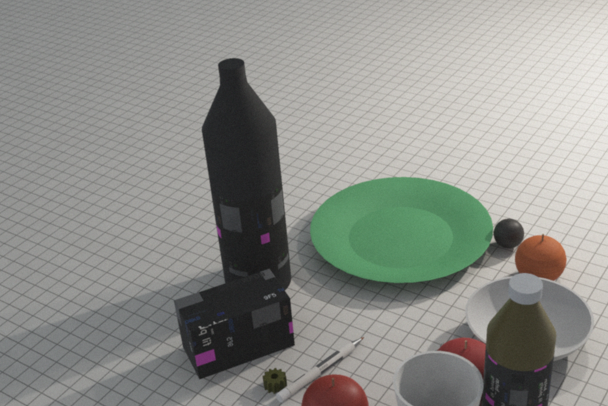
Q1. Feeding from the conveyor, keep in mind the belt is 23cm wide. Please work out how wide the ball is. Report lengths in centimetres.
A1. ~3.8 cm.

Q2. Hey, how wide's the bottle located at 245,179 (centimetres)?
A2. ~8.6 cm.

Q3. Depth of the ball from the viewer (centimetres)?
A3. ~117 cm.

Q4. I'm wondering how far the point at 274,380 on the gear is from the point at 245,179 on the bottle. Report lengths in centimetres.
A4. ~23.4 cm.

